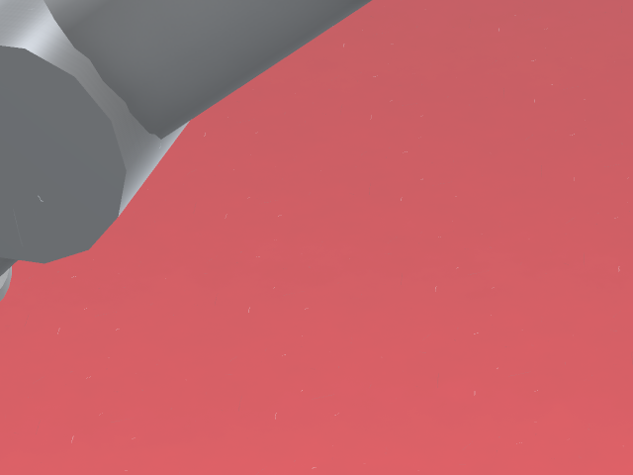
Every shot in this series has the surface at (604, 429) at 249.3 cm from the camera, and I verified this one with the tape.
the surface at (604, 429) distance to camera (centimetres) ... 249.3
